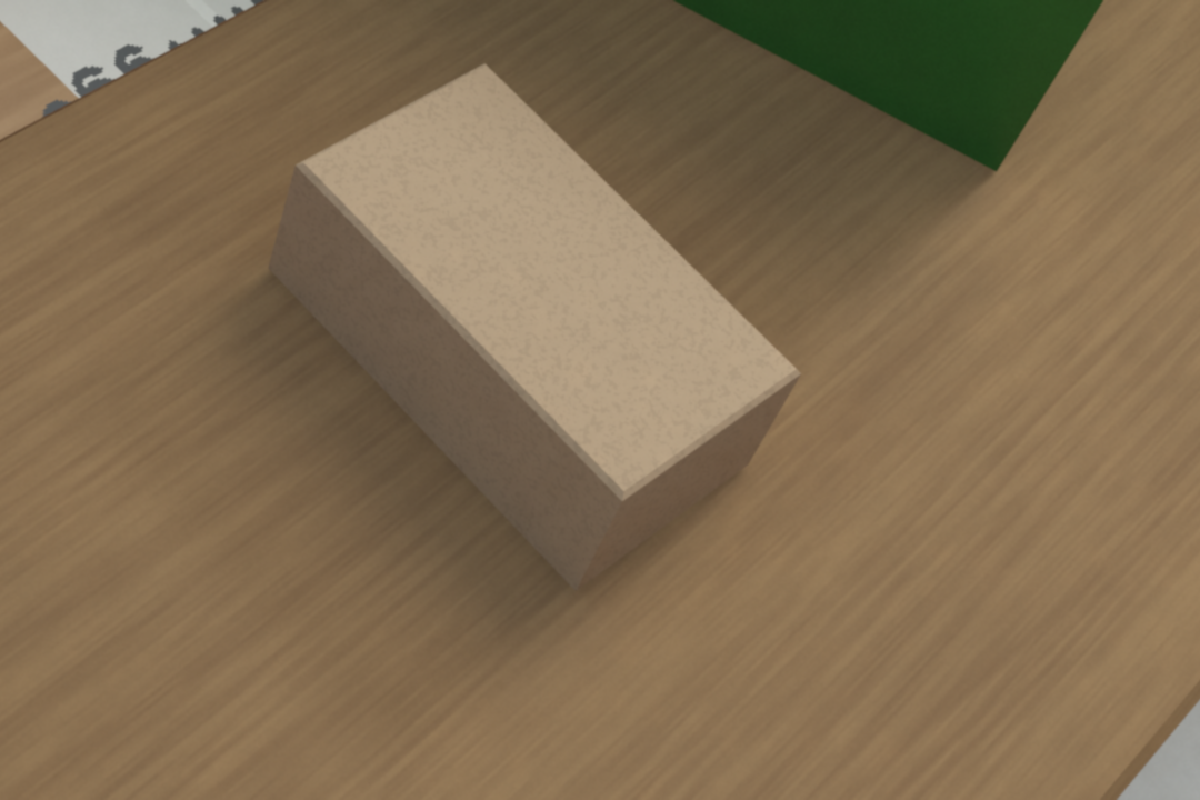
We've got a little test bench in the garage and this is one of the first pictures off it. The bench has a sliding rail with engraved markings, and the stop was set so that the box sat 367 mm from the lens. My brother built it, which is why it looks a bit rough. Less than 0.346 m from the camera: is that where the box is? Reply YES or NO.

NO

